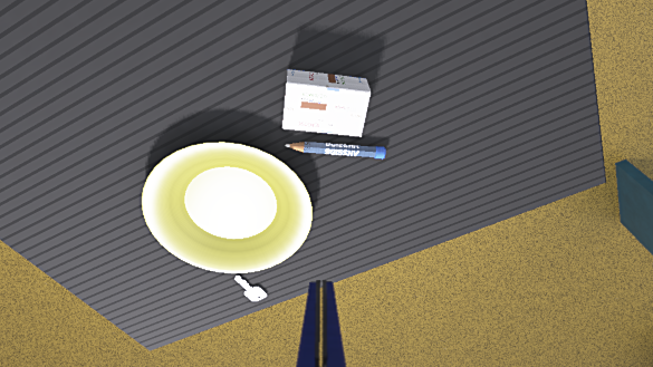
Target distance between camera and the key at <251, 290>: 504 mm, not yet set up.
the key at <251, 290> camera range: 454 mm
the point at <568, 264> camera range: 1752 mm
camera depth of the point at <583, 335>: 2060 mm
